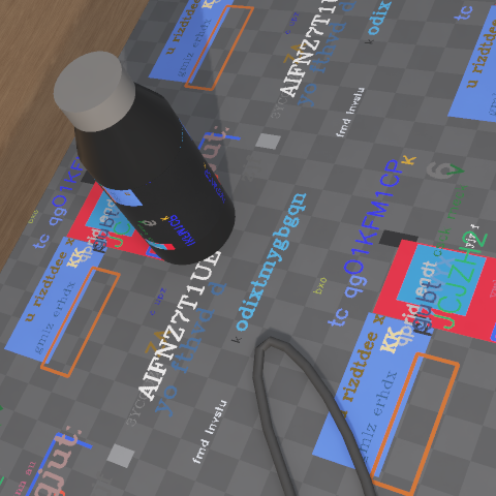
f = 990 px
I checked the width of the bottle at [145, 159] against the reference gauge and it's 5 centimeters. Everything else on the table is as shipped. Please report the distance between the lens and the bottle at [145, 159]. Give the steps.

Physical size = 5.0 cm, as given
Opposite edges: (103, 189), (183, 125)
Size in pixels = sqrt((183 - 103)**2 + (189 - 125)**2) = 102 px
Distance from the camera = focal length * physical size / size in pixels = 990 * 5.0 / 102 = 48.5 cm
